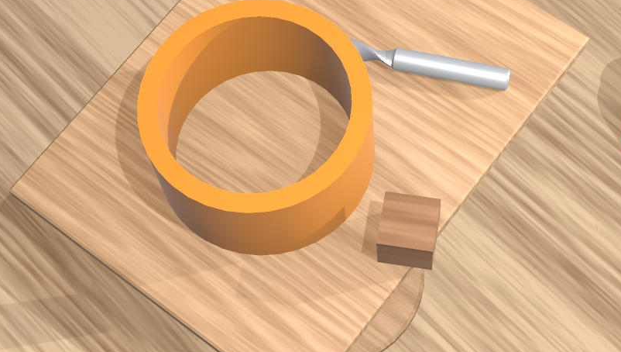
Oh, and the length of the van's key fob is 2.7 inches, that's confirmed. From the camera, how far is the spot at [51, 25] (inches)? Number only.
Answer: 34.3
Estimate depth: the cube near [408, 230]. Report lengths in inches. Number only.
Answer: 21.7
